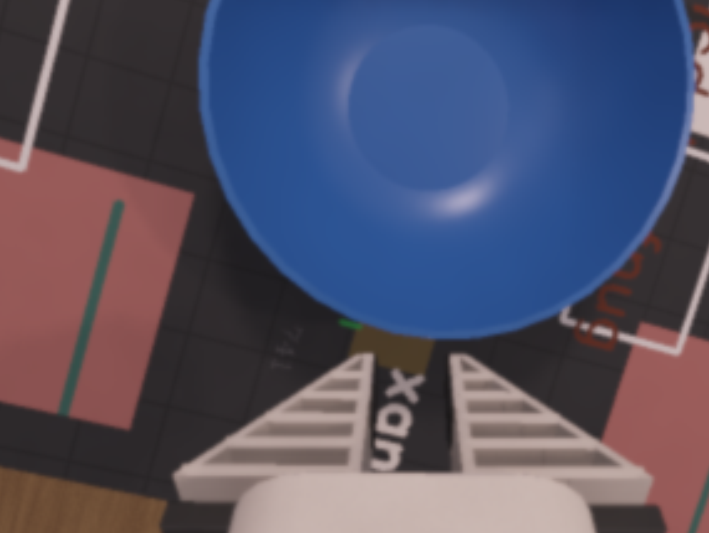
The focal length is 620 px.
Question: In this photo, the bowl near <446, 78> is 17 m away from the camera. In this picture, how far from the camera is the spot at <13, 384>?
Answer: ~0.284 m

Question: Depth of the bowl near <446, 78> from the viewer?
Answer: That 17 m doesn't fit this picture. I'd estimate 0.271 m.

